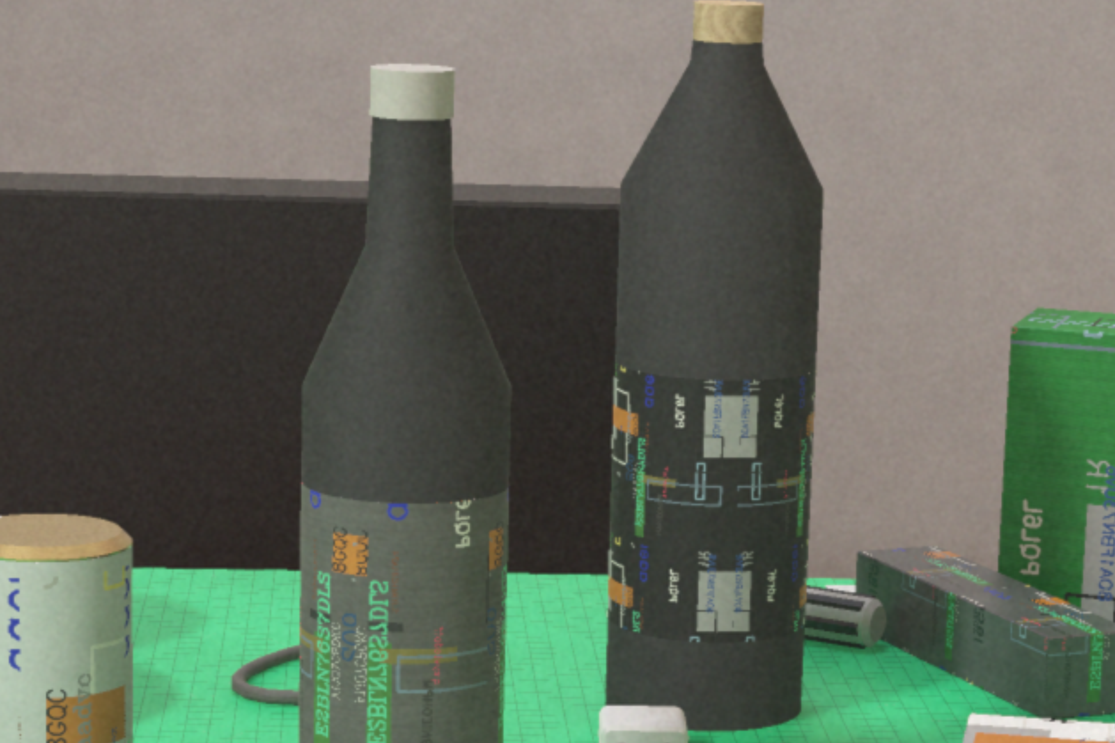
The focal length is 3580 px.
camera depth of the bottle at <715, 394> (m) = 1.53
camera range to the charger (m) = 1.5
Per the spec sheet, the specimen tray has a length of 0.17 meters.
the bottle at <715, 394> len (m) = 0.31
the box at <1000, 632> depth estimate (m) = 1.63
